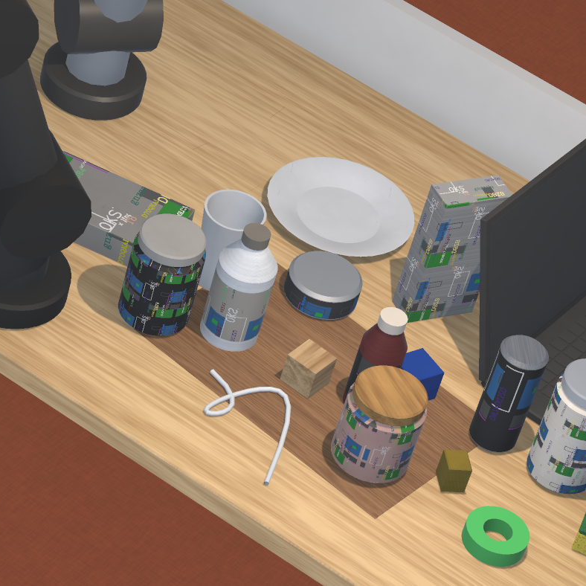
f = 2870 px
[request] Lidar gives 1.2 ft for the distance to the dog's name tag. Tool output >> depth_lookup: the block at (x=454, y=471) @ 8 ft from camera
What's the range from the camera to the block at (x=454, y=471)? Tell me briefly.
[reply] 8 ft from the camera.
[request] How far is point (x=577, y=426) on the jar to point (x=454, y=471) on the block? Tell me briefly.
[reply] I get 0.4 ft.
